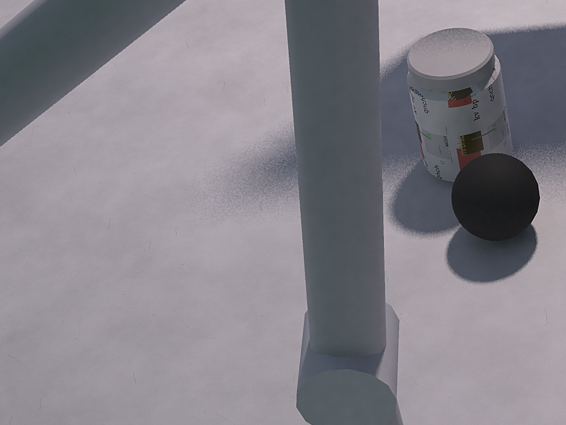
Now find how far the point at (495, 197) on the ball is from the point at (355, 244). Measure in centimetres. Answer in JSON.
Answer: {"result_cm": 35}
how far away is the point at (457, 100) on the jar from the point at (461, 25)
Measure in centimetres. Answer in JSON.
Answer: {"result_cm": 25}
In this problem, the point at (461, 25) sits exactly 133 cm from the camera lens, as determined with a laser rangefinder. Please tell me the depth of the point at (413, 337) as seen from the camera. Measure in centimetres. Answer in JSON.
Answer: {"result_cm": 104.3}
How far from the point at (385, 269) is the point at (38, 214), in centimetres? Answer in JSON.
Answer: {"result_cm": 33.4}
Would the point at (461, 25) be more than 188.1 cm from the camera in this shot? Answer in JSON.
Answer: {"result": false}
